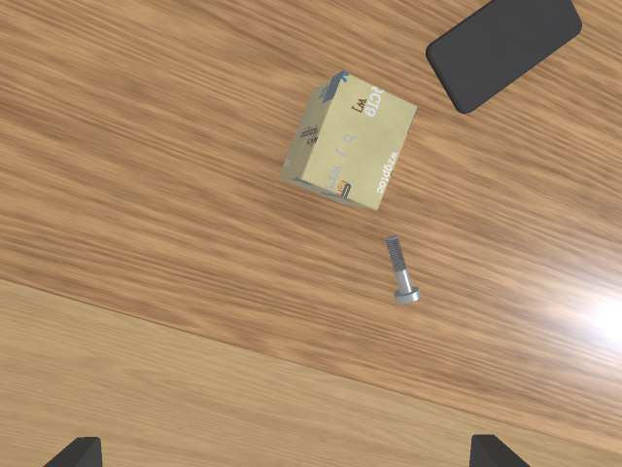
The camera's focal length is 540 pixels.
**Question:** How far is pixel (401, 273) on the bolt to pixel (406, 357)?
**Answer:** About 8.5 cm, straight-line.

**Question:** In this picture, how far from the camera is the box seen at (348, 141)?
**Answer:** Somewhere near 37.4 cm.

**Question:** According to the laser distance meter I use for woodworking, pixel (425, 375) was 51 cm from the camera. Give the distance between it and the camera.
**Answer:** 51 cm.

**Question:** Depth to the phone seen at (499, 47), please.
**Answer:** The depth is 48.1 cm.

